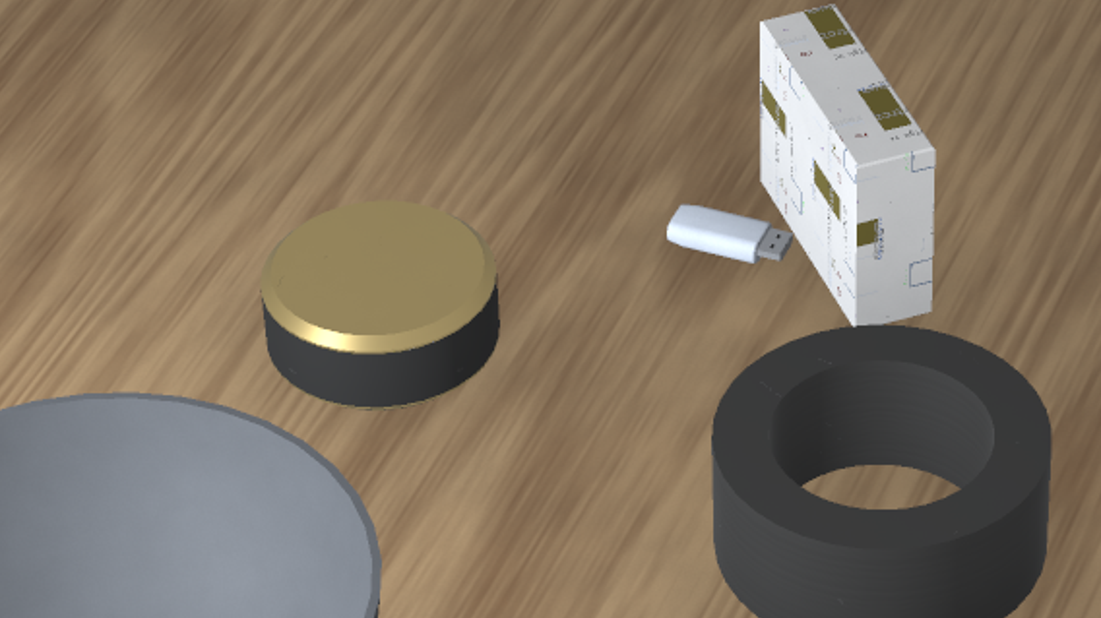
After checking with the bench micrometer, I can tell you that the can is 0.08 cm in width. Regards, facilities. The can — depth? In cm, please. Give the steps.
0.08 cm can't be right, so I'll go by the picture.
Actual span ≈ 8.4 cm
Endpoints: (264, 318), (497, 292)
Span in pixels = √((497 − 264)² + (318 − 292)²) = 234 px
Focal length ≈ 4240 px
Distance = focal length × actual span / span in pixels = 4240 × 8.4 / 234 = 152.2 cm
